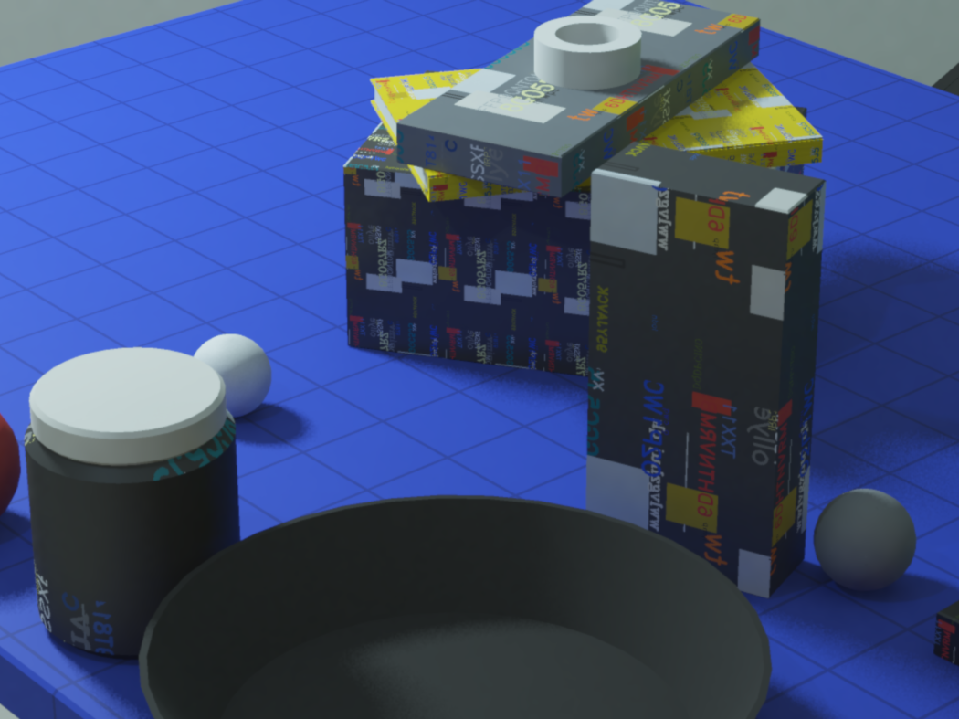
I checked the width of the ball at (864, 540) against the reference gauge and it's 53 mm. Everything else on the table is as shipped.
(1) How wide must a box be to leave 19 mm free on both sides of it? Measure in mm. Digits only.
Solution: 91
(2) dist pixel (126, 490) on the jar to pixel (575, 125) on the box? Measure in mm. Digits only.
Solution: 403
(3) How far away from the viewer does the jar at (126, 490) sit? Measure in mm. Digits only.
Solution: 1396
